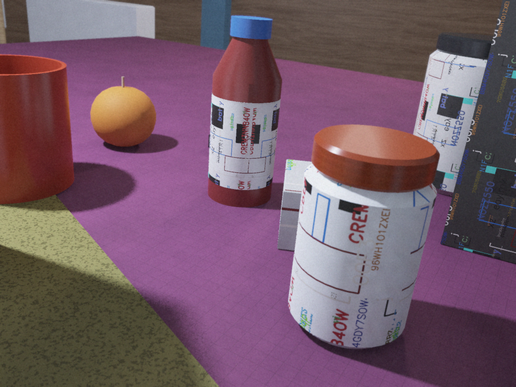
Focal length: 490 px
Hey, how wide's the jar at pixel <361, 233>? 5.9 cm
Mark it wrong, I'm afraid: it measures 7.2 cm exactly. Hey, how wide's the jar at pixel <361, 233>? 7.2 cm
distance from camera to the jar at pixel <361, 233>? 26 cm
